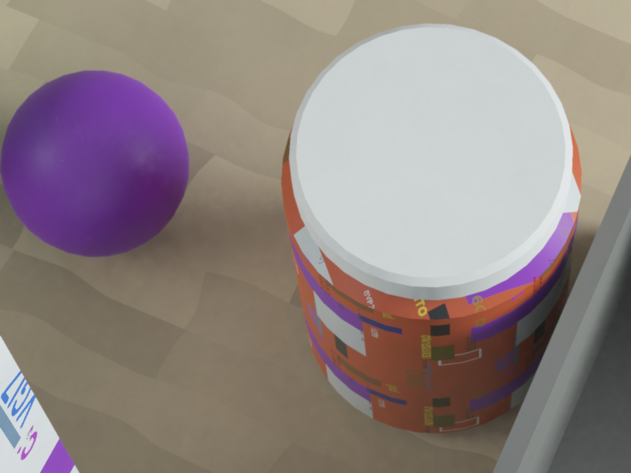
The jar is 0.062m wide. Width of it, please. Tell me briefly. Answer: 0.062m wide.
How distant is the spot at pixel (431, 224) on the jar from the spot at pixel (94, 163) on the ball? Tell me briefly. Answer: It comes to 0.112m.
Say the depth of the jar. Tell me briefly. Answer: The camera is 0.514m from the jar.
